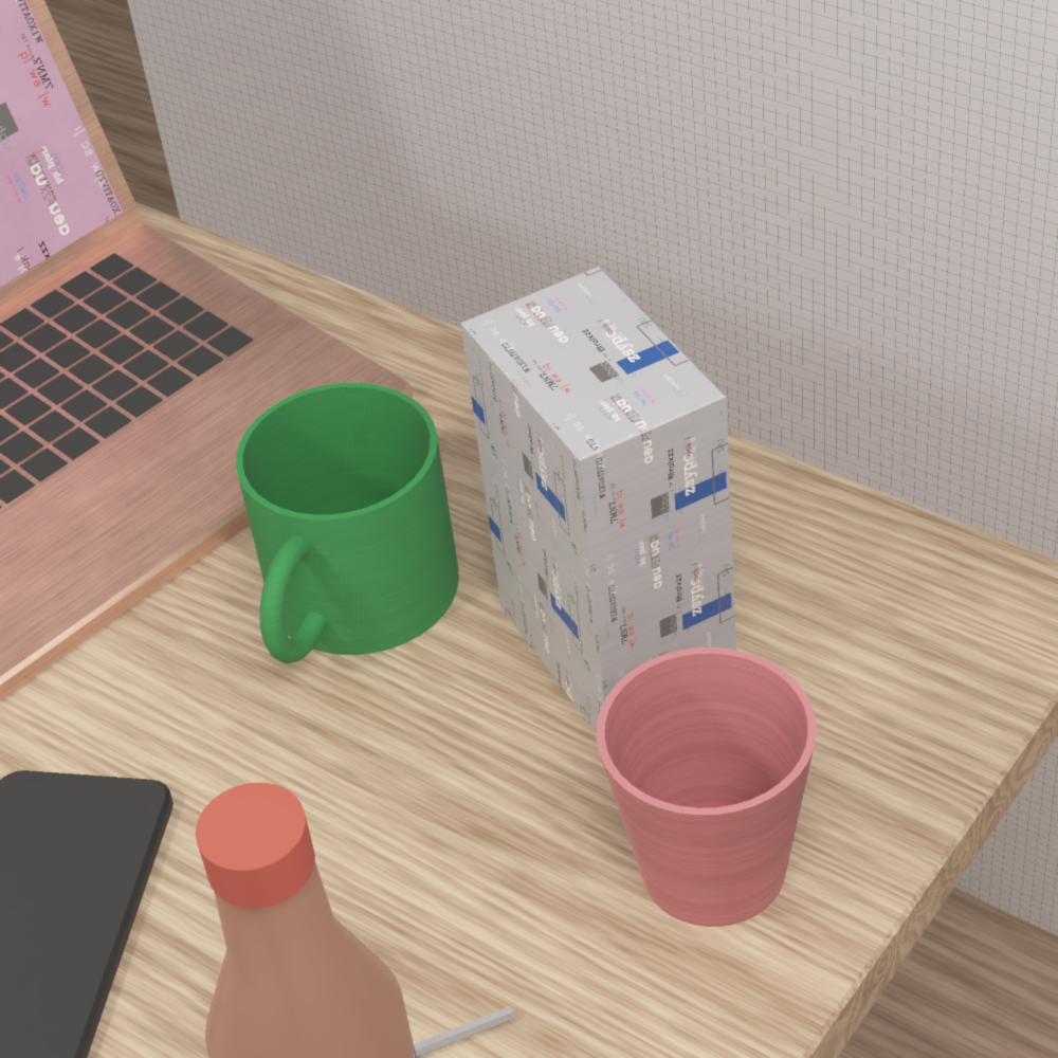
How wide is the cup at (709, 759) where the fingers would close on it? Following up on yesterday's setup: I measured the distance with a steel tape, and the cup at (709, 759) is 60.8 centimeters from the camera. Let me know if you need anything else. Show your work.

Depth ≈ 60.8 cm (given)
Opposite edges: (621, 815), (813, 750)
Apparent size = √((813 - 621)² + (815 - 750)²) = 203 px
Focal length ≈ 2290 px
Physical size = depth · apparent size / focal length = 60.8 · 203 / 2290 = 5.4 cm
